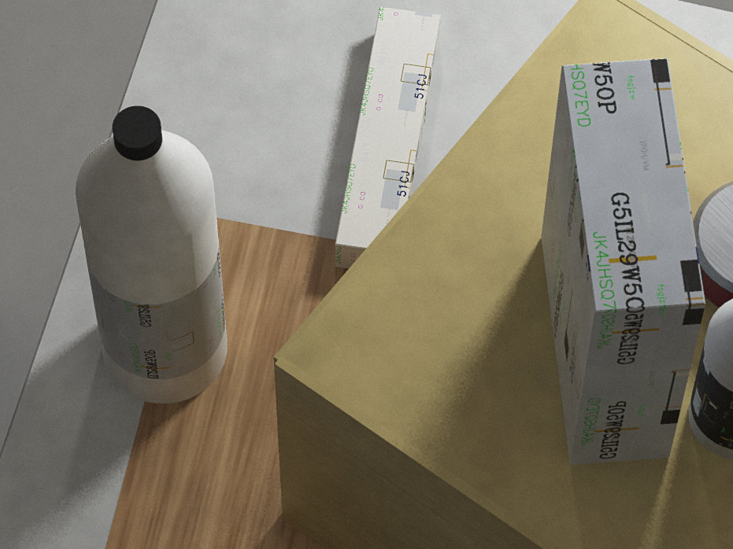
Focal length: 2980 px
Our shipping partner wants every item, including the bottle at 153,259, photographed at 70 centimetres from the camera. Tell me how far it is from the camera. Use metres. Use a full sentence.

Measured from the camera, the bottle at 153,259 is 1.89 m away.

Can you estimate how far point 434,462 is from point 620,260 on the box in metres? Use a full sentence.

A string stretched from point 620,260 on the box to point 434,462 would measure 0.23 m.

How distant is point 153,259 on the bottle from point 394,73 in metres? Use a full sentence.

From point 153,259 on the bottle to point 394,73 it is 0.34 m.

